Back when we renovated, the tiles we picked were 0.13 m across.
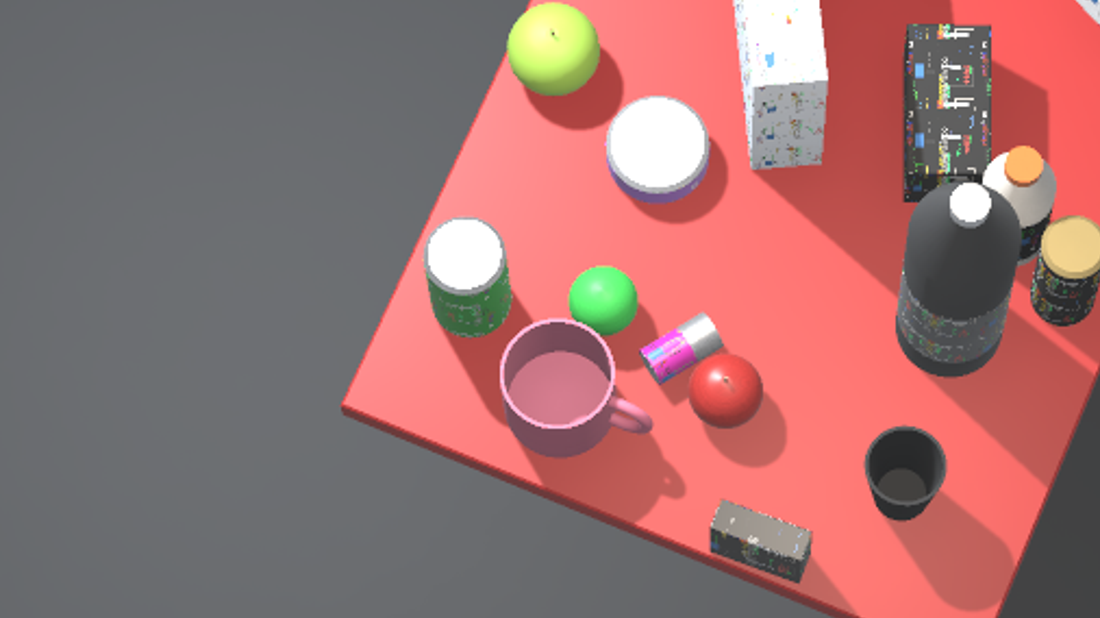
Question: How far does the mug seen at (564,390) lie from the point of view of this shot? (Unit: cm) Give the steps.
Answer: Actual span ≈ 9.2 cm
Edges: (506, 405), (613, 370)
Span in pixels = √((613 − 506)² + (405 − 370)²) = 113 px
Focal length ≈ 4600 px
Distance = focal length × actual span ÷ span in pixels = 4600 × 9.2 ÷ 113 = 374.5 cm
